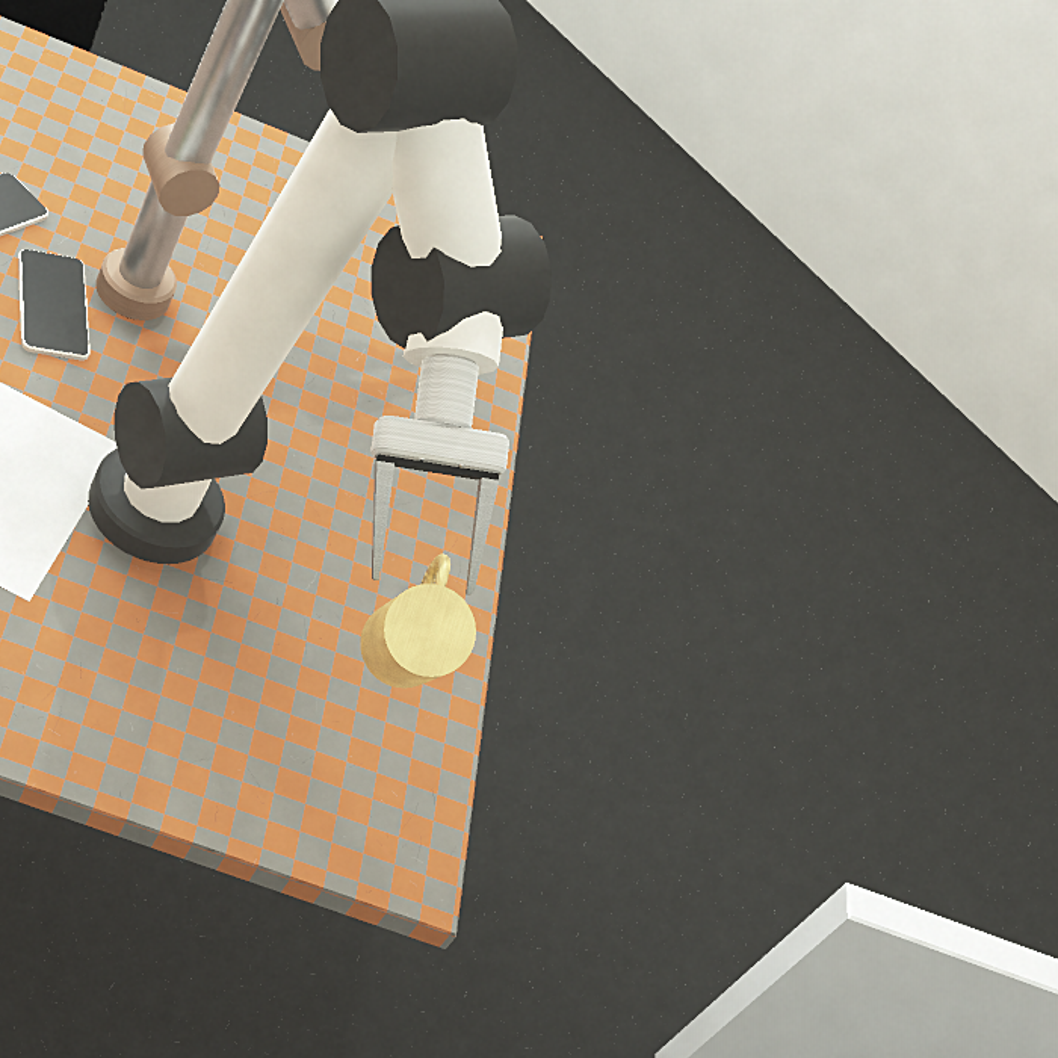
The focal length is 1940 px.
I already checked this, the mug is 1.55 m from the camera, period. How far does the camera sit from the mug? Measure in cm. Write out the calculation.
Depth = 155.0 cm (given)
There's nothing to calculate: the depth is 155.0 cm.
